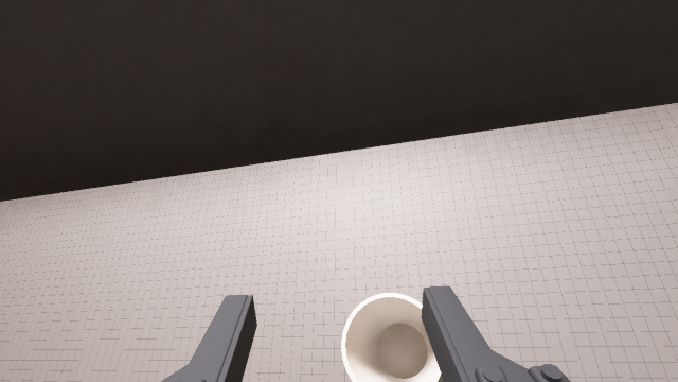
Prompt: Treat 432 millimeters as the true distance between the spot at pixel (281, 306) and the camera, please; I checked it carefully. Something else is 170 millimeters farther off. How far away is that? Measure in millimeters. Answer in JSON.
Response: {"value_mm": 602}

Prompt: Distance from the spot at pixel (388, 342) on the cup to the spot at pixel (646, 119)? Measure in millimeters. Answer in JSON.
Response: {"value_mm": 413}

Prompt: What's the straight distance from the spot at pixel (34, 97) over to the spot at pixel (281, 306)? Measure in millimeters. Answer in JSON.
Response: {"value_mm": 745}

